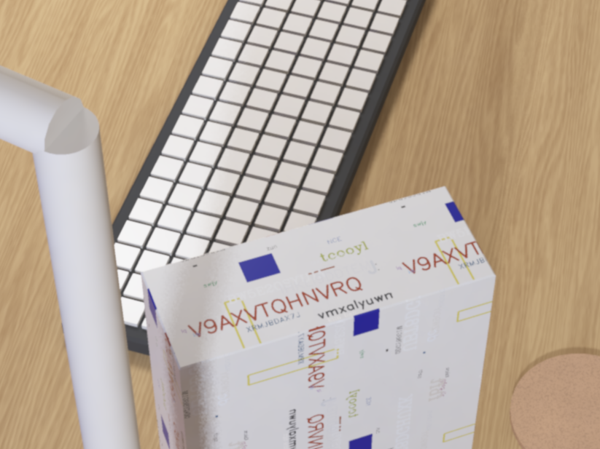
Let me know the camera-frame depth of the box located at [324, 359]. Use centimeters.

83cm.

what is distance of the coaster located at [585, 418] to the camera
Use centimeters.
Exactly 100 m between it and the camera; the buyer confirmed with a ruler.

I think there's been a mix-up: it looks like 100cm, not 100 m.

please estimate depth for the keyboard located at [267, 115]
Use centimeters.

114cm.

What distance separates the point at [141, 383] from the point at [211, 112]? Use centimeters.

21cm.

